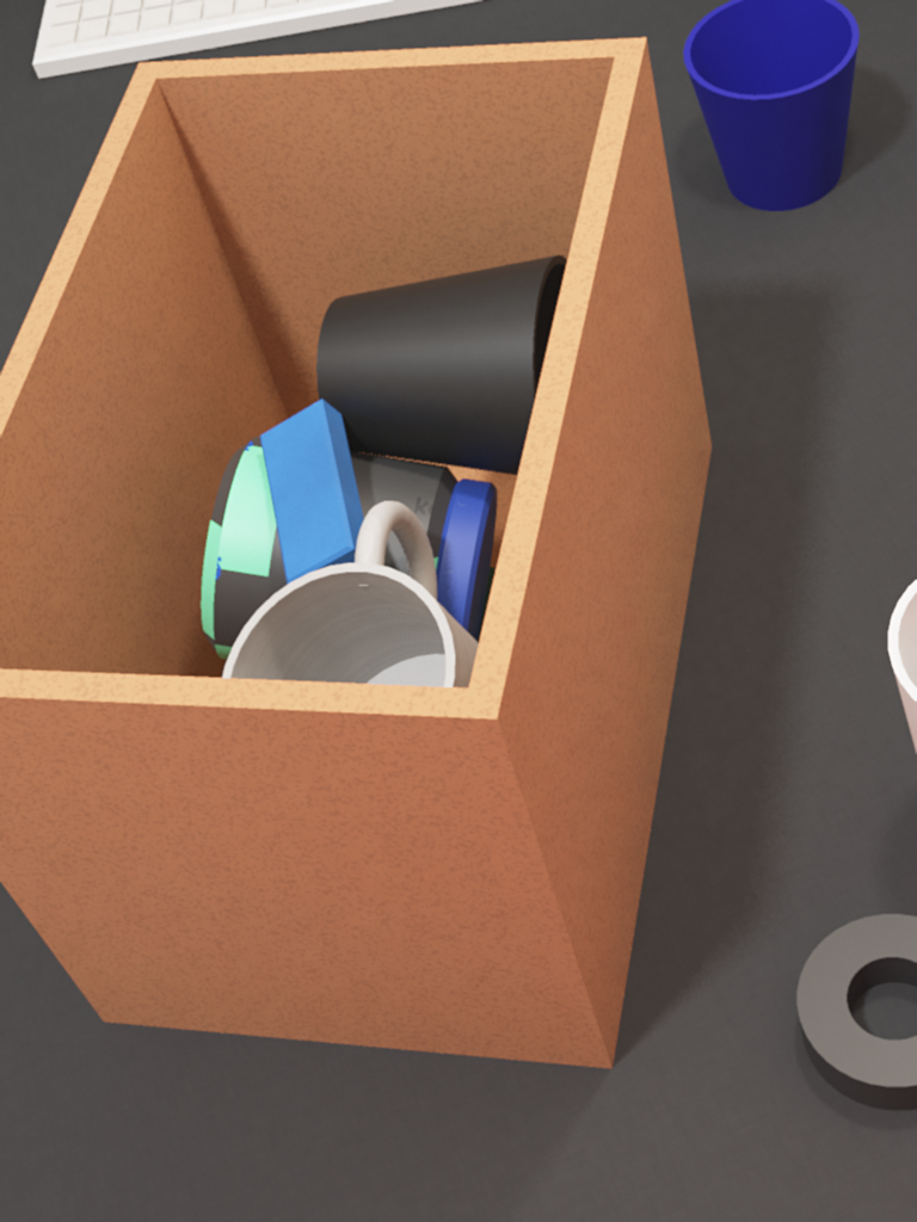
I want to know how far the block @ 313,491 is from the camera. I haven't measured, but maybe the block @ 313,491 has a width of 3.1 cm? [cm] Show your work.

Real size ≈ 3.1 cm
Edge pixels: (271, 498), (354, 482)
Apparent size = √((354 - 271)² + (498 - 482)²) = 85 px
Focal length ≈ 2040 px
Depth = focal length · real size / apparent size = 2040 · 3.1 / 85 = 74.4 cm
